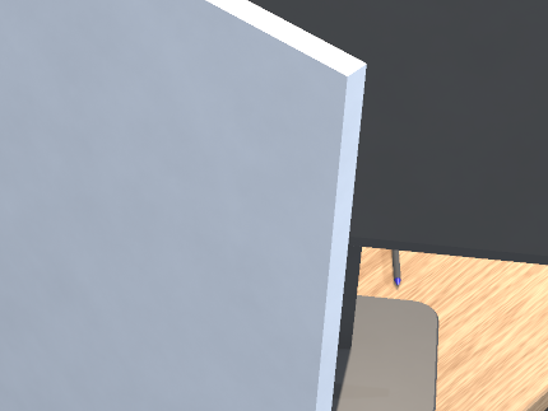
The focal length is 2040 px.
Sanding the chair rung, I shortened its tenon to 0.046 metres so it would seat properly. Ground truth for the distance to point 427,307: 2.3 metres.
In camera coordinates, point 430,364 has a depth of 2.23 metres.
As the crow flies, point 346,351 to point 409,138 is 0.31 metres.
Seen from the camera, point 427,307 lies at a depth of 2.3 metres.
